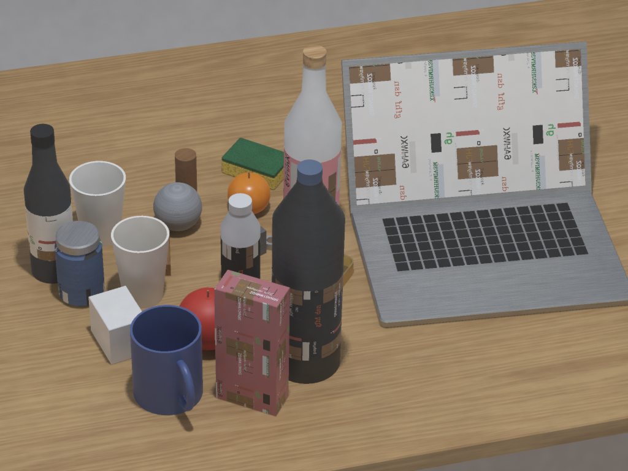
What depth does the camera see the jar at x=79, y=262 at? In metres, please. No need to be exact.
2.6 m

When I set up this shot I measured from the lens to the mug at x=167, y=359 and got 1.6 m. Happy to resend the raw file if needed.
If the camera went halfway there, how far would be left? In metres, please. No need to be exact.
0.8 m

